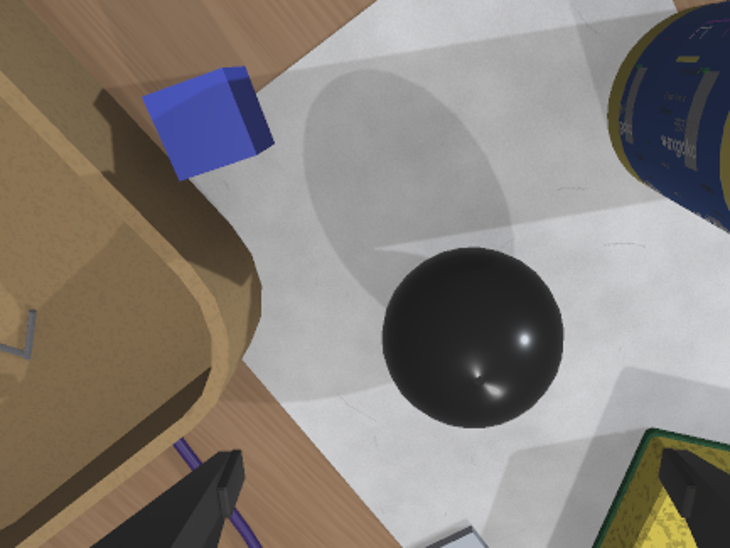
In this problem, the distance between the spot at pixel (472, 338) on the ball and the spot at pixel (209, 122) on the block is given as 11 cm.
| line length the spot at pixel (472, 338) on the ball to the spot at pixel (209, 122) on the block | 11 cm |
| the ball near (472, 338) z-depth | 19 cm |
